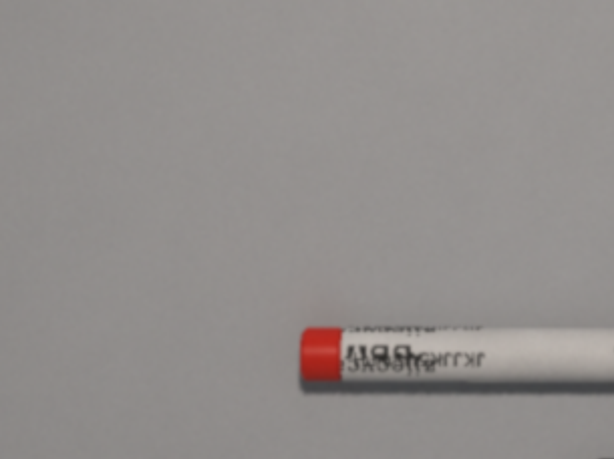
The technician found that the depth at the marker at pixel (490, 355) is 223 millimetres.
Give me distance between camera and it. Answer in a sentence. The depth of the marker at pixel (490, 355) is 223 millimetres.
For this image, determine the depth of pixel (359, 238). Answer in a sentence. The depth of pixel (359, 238) is 234 millimetres.
